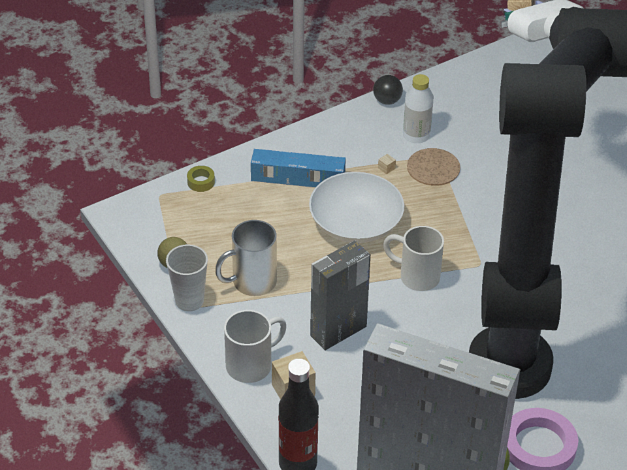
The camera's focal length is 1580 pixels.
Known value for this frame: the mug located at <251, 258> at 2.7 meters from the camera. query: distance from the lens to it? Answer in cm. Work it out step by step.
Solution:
Depth = 270.0 cm, as given
There's nothing to calculate: the depth is 270.0 cm.
